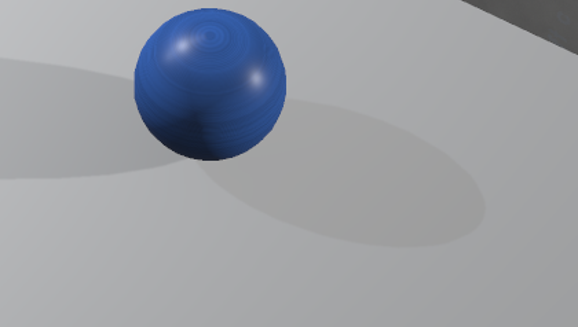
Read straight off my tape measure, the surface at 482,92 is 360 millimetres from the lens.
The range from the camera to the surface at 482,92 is 360 millimetres.
